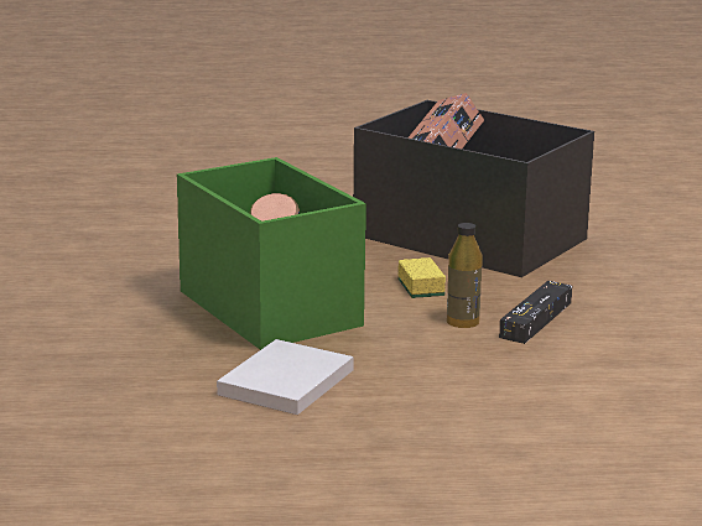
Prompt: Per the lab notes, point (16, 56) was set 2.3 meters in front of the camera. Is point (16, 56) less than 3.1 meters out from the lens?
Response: yes

